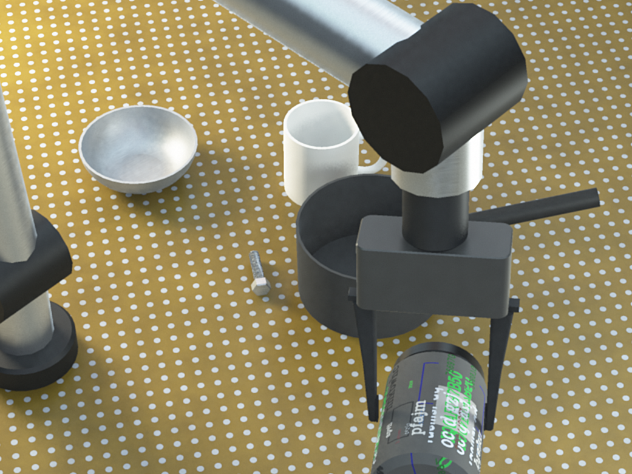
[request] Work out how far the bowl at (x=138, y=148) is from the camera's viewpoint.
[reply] 82 in
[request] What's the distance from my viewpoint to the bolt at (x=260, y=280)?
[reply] 75 in
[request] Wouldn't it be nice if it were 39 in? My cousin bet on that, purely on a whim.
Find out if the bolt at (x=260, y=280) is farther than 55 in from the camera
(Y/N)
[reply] Y
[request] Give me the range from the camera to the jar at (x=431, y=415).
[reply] 51 in
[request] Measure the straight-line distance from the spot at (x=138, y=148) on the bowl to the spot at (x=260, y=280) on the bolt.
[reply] 11 in
